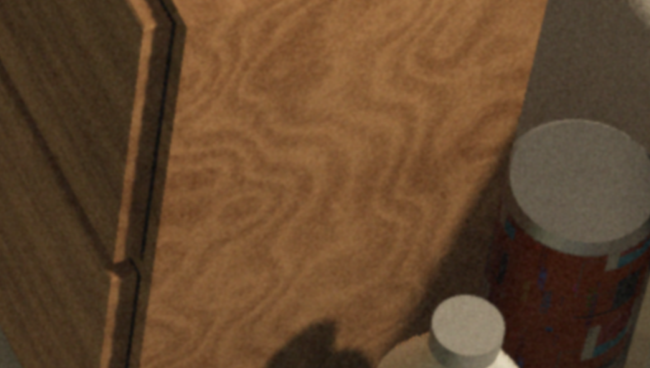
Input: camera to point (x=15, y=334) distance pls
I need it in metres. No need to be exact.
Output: 2.1 m
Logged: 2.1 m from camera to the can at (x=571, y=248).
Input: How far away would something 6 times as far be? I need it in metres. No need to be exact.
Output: 12.6 m
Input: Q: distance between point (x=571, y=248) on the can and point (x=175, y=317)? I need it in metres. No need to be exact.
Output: 0.2 m
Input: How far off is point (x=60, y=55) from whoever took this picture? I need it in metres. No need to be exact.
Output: 2 m
